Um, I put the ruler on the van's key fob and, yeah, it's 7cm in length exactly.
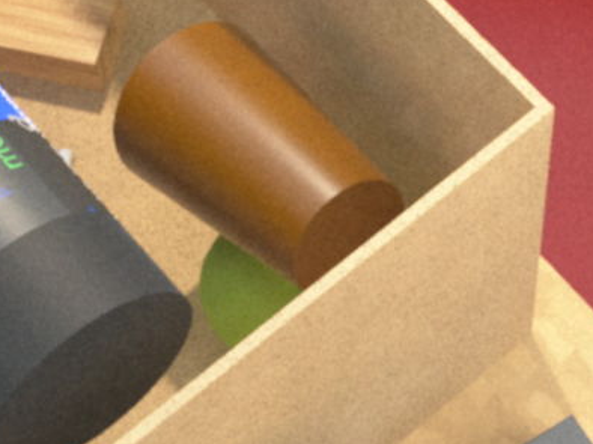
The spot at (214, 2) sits 93cm from the camera.
